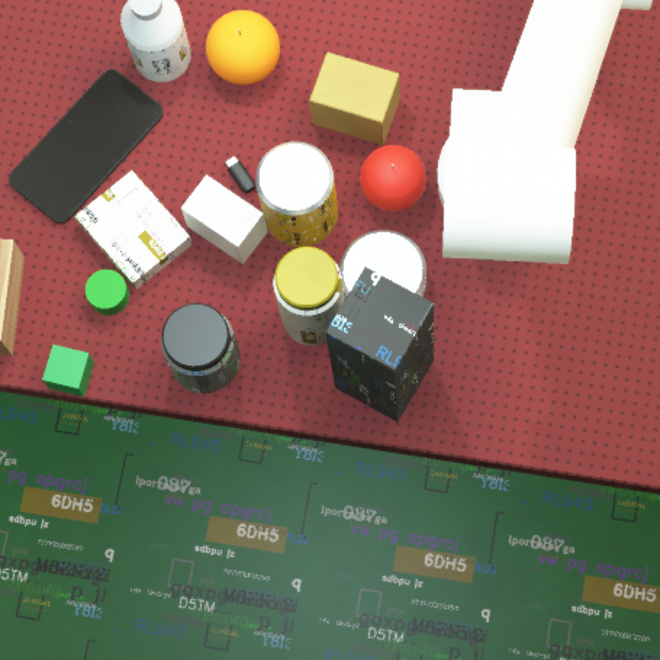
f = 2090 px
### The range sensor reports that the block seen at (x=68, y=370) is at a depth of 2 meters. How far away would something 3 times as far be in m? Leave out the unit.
6

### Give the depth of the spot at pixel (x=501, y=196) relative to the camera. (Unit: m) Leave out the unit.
1.74

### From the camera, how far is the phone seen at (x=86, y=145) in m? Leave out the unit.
2.09

